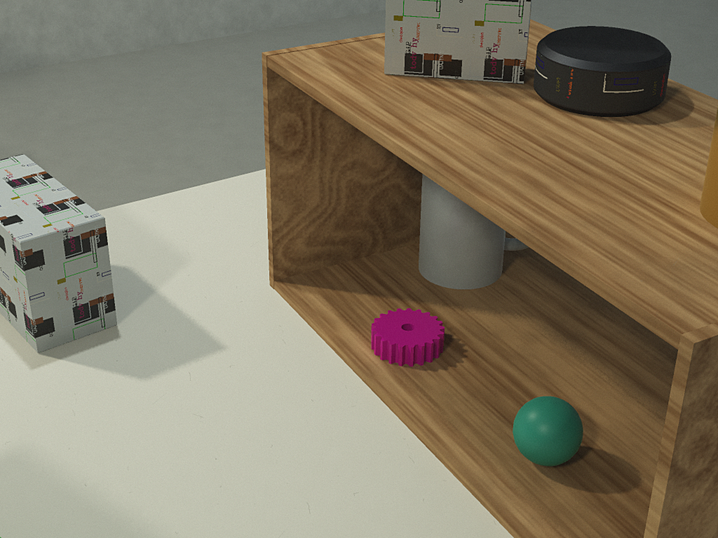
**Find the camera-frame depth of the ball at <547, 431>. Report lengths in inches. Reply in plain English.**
The ball at <547, 431> sits about 25.9 inches away.

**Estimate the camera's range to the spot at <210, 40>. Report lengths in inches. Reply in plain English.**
Somewhere near 168.1 inches.

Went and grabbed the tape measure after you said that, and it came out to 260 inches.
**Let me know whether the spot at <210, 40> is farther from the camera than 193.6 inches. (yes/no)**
Yes

